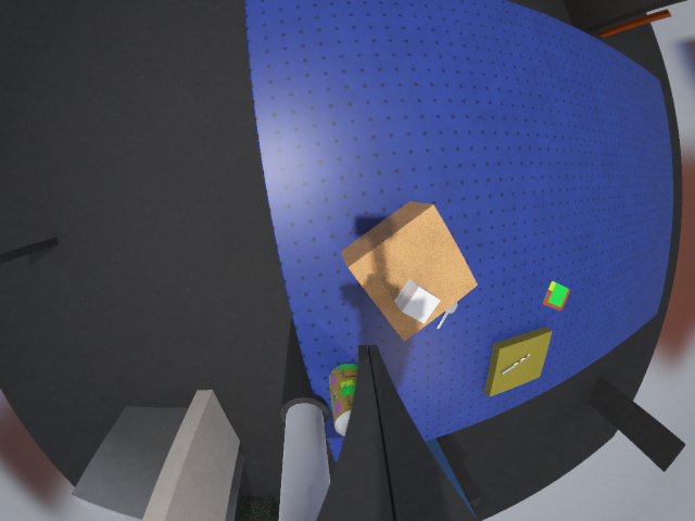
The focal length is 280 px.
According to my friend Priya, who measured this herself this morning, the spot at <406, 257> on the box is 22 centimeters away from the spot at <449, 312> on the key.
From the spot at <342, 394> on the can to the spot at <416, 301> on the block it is 22 centimeters.
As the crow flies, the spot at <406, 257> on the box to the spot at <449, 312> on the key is 22 centimeters.
